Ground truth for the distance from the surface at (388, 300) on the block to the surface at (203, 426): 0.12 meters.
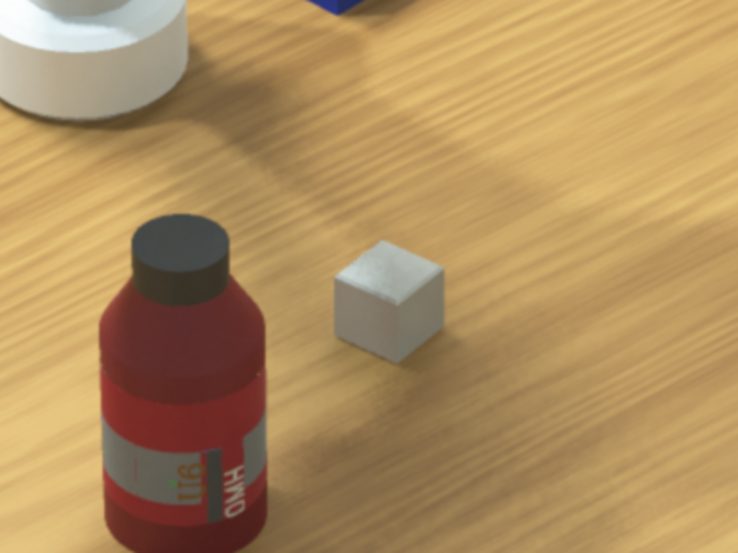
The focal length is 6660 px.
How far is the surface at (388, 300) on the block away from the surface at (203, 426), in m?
0.12 meters

